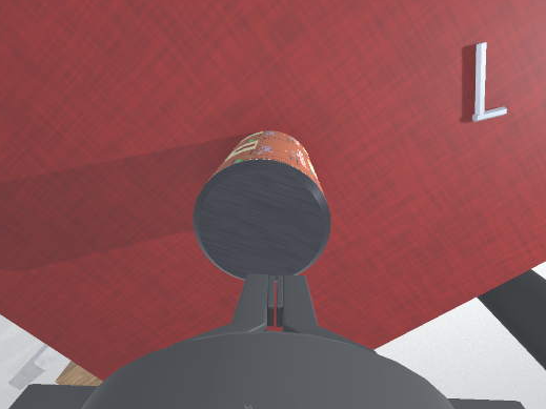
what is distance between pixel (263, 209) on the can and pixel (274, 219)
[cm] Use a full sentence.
From pixel (263, 209) on the can to pixel (274, 219) it is 0.7 cm.
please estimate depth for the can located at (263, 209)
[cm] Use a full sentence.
The can located at (263, 209) has a depth from the camera of 13.6 cm.
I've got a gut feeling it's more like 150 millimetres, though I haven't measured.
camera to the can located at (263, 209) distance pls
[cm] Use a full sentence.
The can located at (263, 209) sits 13.6 cm from the camera.
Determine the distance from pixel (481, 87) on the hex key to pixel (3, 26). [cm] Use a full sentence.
A string stretched from pixel (481, 87) on the hex key to pixel (3, 26) would measure 36.8 cm.
